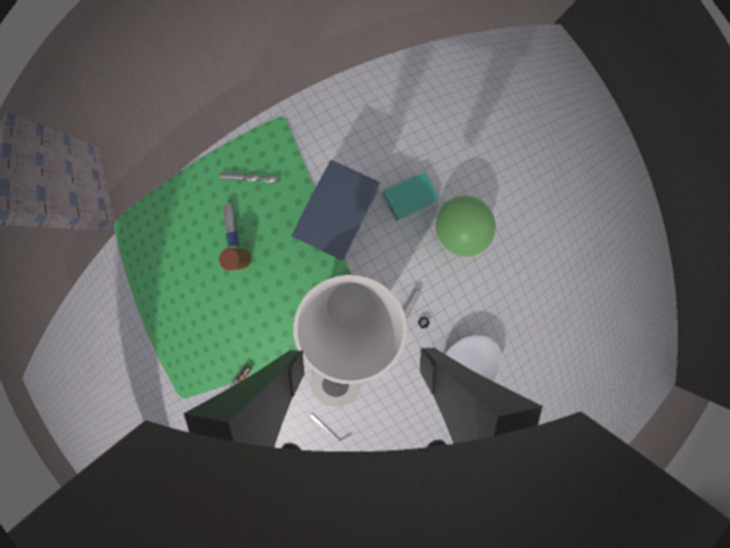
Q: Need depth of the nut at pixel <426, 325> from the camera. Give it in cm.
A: 31.4 cm
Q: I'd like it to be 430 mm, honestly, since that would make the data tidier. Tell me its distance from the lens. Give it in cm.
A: 31.4 cm
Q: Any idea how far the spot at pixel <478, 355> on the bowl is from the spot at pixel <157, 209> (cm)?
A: 46.8 cm
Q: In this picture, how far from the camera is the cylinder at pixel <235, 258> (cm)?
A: 26.3 cm
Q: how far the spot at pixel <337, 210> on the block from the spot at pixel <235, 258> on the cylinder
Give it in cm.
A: 12.2 cm
